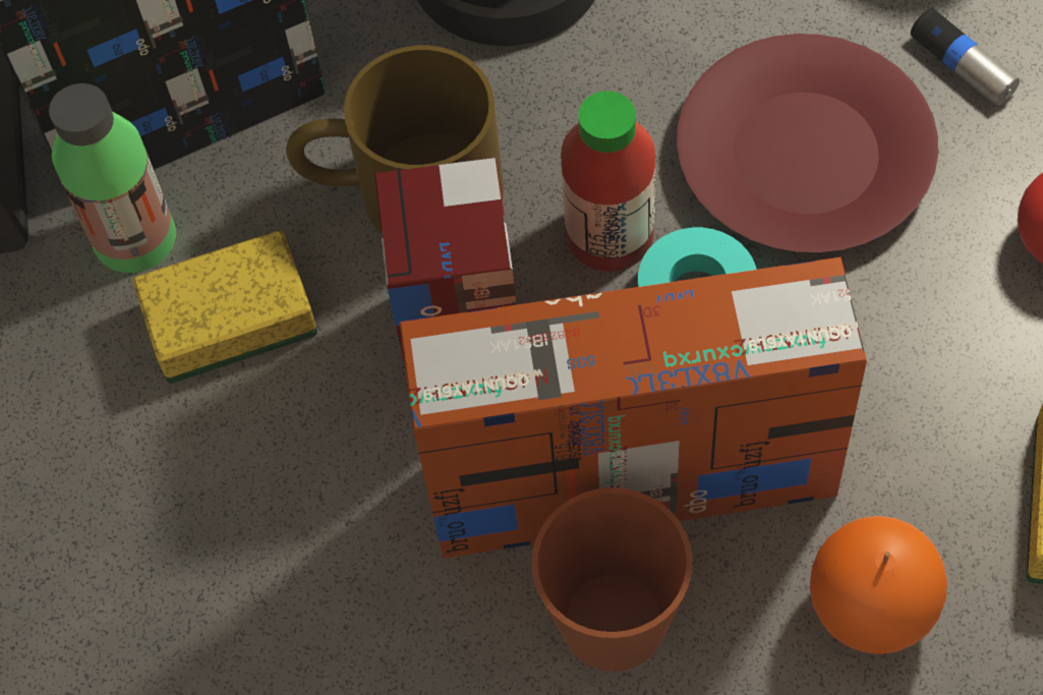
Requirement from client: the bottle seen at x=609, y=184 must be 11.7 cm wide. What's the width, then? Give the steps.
Depth: about 106.9 cm
Opposite edges: (562, 181), (654, 181)
Size in the image = 654 - 562 = 92 px
Focal length: about 2000 px
Actual size = depth * size in the image / focal length = 106.9 * 92 / 2000 = 4.9 cm
